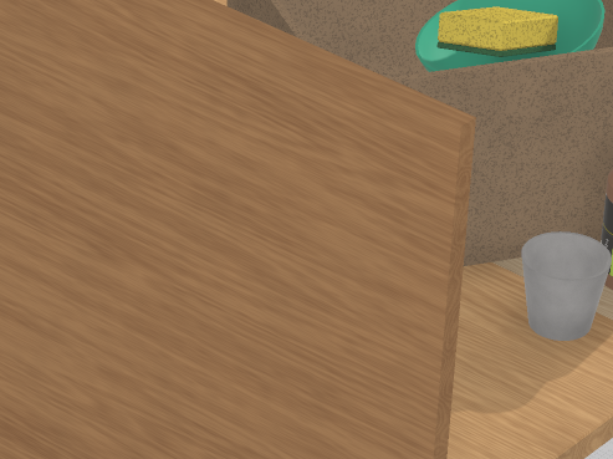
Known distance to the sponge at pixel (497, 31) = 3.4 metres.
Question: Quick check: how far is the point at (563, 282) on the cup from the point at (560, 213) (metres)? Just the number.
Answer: 0.16

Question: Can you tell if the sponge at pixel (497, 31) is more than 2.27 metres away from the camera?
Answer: Yep

